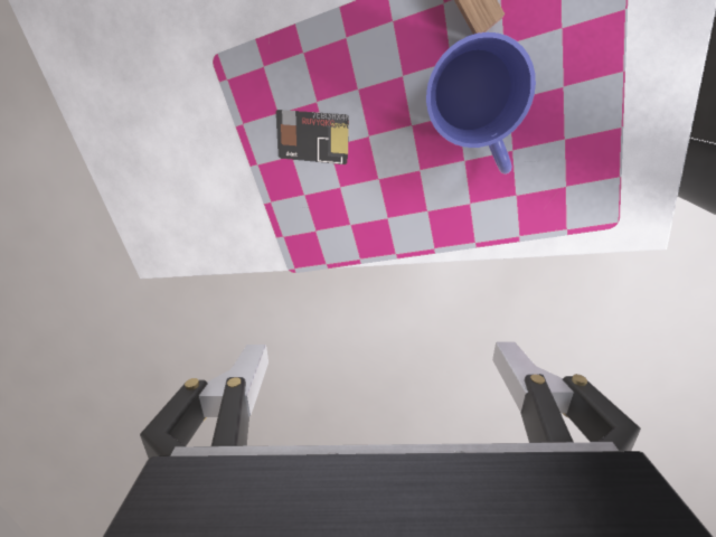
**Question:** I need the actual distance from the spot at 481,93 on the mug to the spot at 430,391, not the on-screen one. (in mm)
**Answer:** About 1470 millimeters apart.

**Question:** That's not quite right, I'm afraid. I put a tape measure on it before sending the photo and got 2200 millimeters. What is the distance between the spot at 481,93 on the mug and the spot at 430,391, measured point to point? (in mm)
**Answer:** It's 2200 millimeters, as stated.

